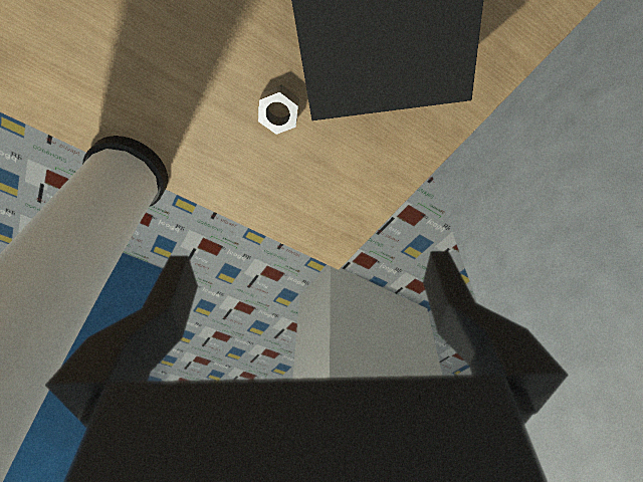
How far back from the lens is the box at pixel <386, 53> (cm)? ~29.1 centimetres
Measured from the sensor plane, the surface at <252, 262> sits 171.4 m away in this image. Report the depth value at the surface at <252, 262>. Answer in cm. I think there's been a mix-up: it looks like 171.4 centimetres, not 171.4 m.
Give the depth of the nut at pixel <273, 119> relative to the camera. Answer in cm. ~40.1 centimetres
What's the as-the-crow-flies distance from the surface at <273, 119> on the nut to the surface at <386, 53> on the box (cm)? ~14.8 centimetres
